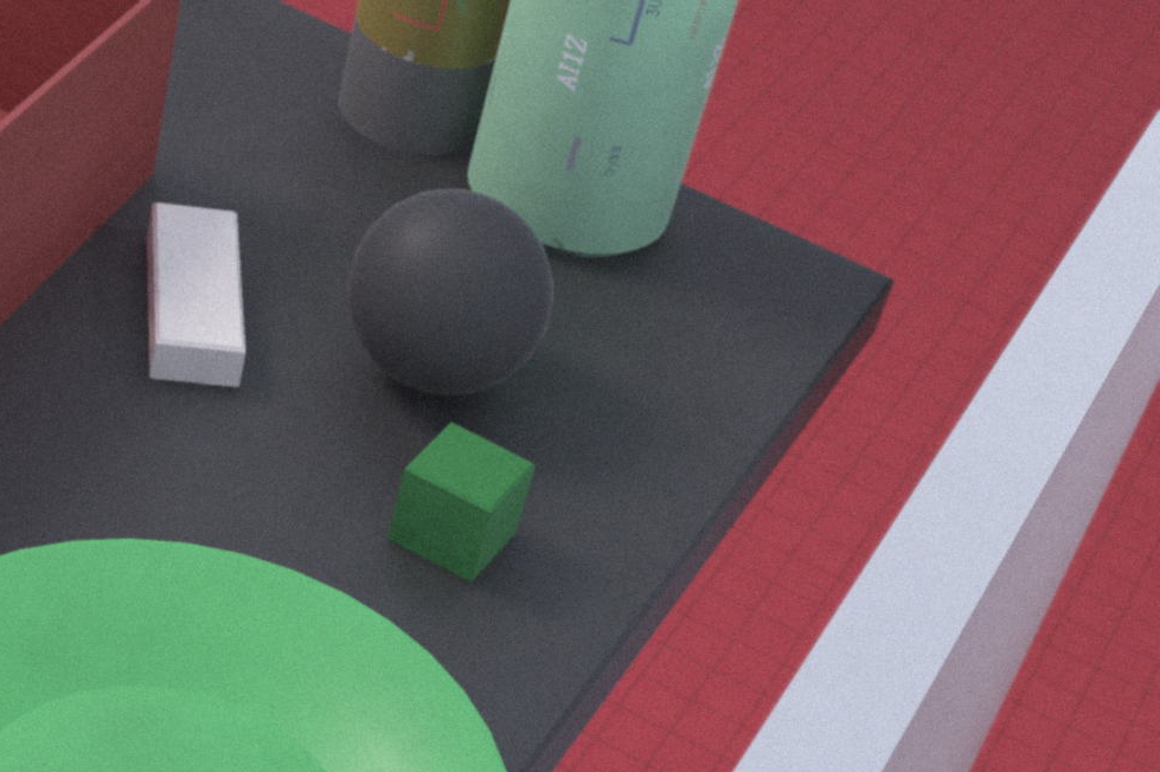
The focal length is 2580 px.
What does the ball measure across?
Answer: I'd put it at 7 cm.
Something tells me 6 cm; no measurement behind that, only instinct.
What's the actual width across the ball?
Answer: Probably around 7 cm.
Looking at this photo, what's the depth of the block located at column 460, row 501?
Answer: It's about 81.8 cm away.
